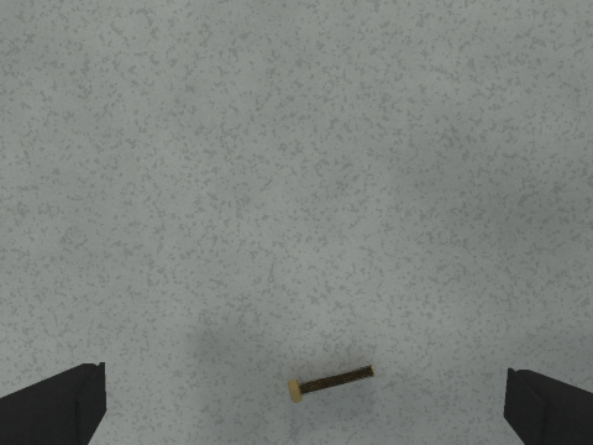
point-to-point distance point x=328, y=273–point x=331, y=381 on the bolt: 3.9 cm
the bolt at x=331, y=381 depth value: 21.2 cm
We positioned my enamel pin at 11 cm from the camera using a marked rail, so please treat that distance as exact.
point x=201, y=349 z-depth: 21.3 cm
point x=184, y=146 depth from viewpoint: 19.9 cm
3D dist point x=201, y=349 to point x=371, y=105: 10.5 cm
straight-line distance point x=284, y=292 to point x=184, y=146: 6.2 cm
